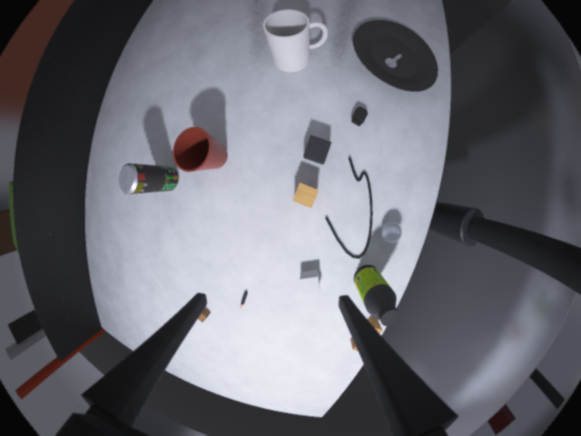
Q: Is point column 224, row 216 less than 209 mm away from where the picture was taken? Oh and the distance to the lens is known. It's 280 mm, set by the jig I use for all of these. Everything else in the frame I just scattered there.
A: no
